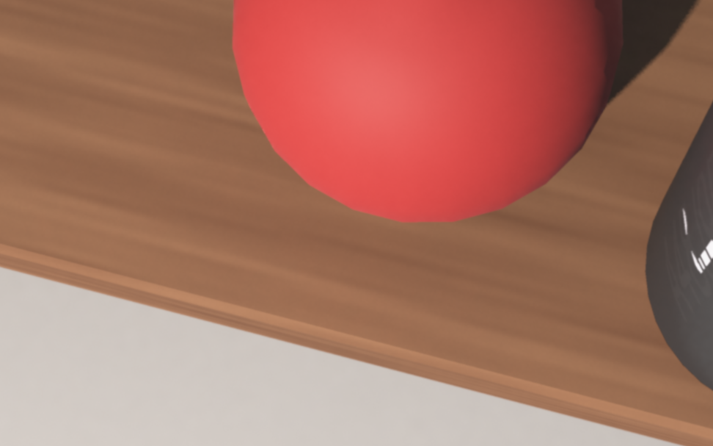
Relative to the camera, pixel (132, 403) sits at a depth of 117.7 centimeters.
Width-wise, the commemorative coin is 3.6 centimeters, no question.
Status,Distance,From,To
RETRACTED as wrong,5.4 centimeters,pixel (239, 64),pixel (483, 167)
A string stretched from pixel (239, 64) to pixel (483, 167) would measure 5.7 centimeters.
